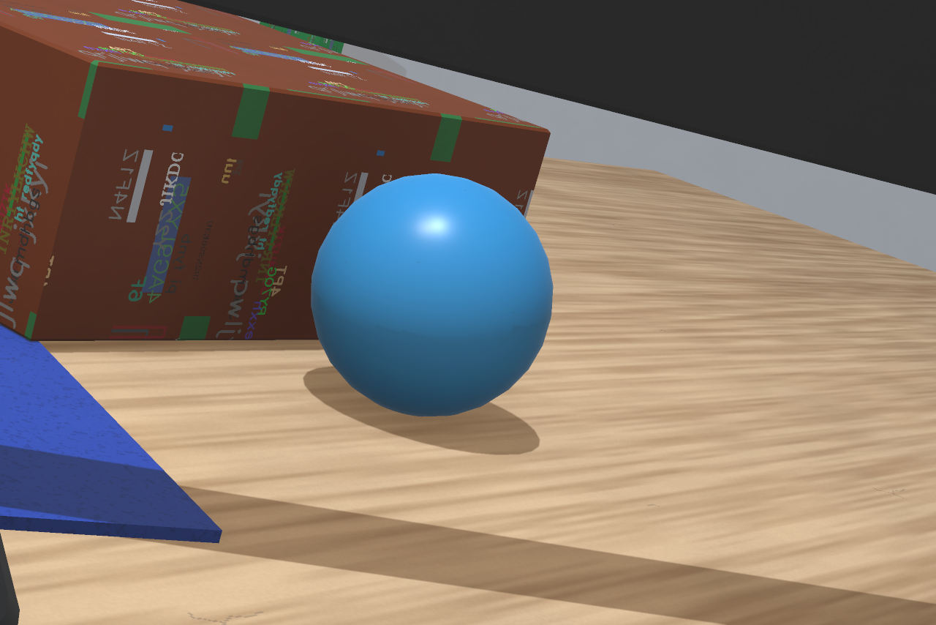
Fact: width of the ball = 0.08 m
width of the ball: 0.08 m
